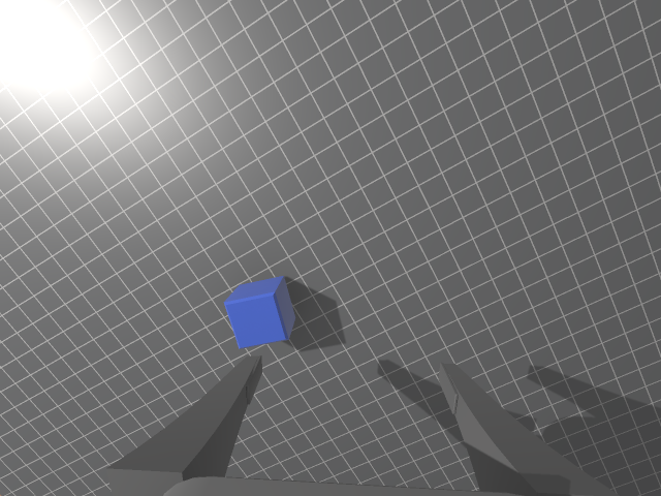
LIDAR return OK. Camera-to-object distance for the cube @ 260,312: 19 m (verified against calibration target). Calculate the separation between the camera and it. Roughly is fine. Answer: About 19 centimetres, going by the photo. Is 19 m a typo?
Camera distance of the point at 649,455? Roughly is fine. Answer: 25 centimetres or so.
